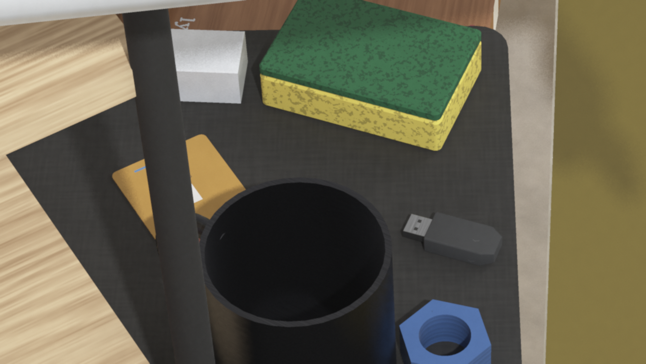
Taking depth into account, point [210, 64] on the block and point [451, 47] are 12.5 centimetres apart.
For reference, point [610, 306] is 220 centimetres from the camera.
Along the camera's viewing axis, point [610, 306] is 220 centimetres out.
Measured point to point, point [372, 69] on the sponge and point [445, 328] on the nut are 16.6 centimetres apart.
